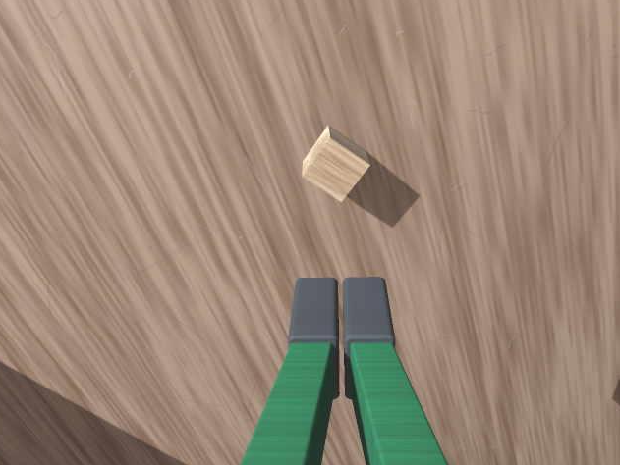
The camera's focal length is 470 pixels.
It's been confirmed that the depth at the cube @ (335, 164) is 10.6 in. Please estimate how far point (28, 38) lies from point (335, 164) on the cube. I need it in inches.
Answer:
7.4
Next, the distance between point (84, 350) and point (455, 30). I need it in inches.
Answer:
13.7
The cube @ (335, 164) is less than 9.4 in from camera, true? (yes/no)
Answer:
No
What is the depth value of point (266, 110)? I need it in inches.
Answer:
11.1
